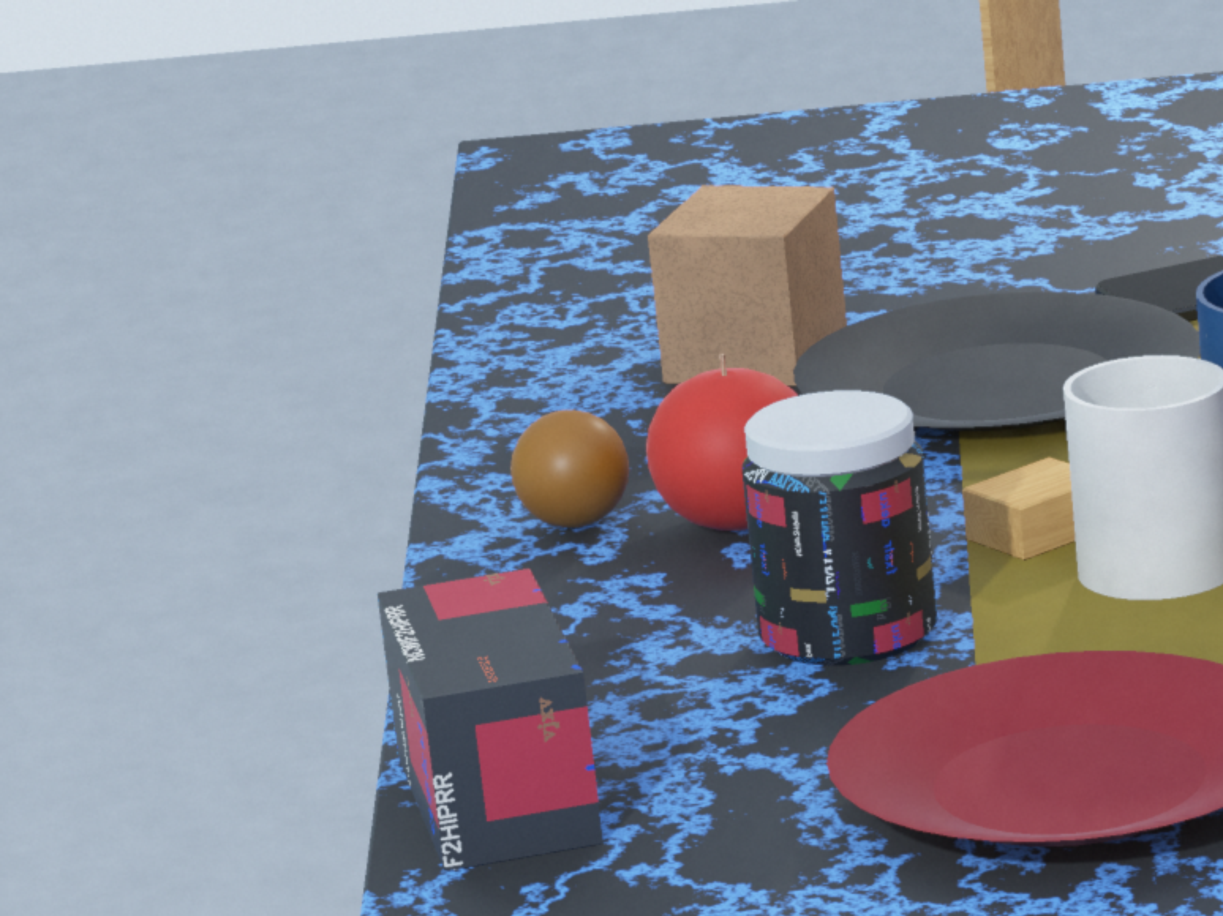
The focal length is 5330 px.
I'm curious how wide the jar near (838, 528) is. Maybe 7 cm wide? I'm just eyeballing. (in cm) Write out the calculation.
Depth ~ 236.7 cm
Edge pixels: (749, 536), (928, 520)
Size in pixels = sqrt((928 - 749)**2 + (536 - 520)**2) = 180 px
Real size = depth * size in pixels / focal length = 236.7 * 180 / 5330 = 8.0 cm
